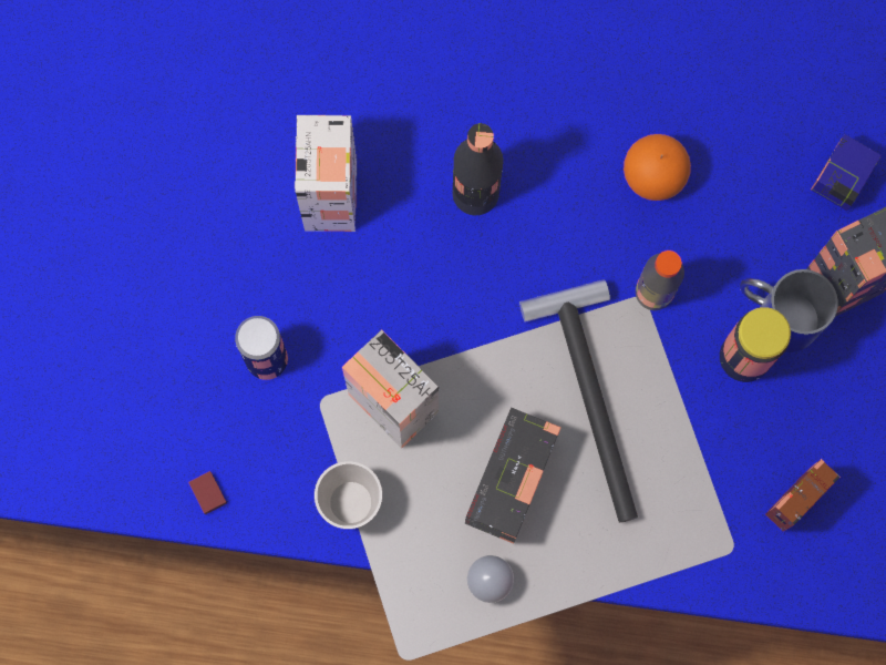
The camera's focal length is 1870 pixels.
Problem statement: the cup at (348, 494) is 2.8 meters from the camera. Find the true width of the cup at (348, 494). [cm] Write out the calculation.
Depth ≈ 280.0 cm, as given
Endpoints: (315, 494), (381, 494)
Size in the image = 381 − 315 = 66 px
Real size = depth × size in the image / focal length = 280.0 × 66 / 1870 = 9.9 cm
